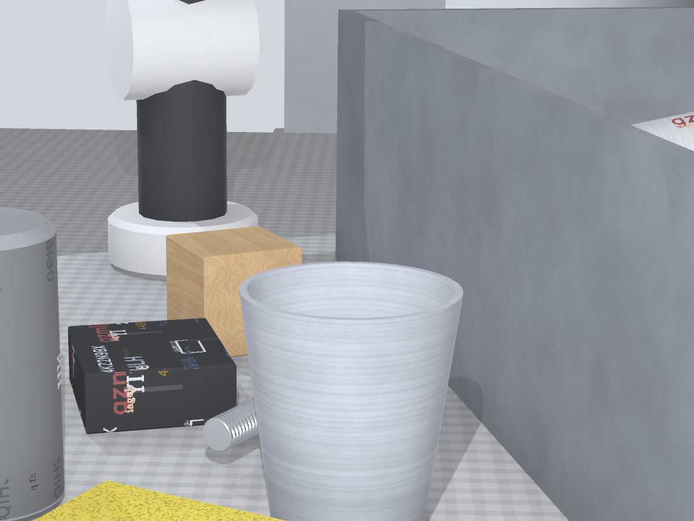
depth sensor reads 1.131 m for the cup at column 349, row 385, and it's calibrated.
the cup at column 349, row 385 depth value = 1.131 m.
